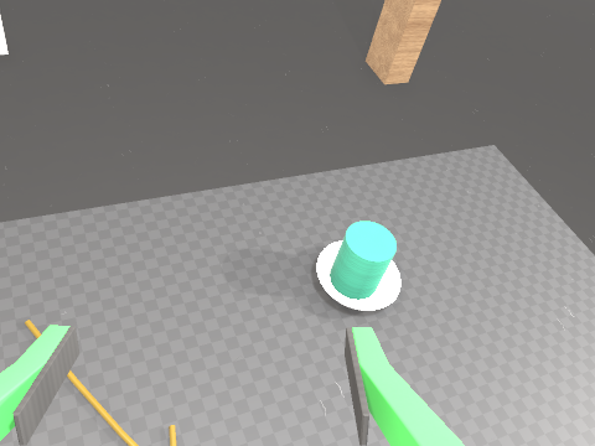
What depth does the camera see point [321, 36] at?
about 89.1 inches

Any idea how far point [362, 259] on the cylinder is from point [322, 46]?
about 75 inches

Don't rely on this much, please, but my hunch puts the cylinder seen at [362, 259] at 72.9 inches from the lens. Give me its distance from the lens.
about 18.1 inches

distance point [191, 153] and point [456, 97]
about 43.5 inches

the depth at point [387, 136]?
about 74.5 inches

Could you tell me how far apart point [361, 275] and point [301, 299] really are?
about 2.3 inches

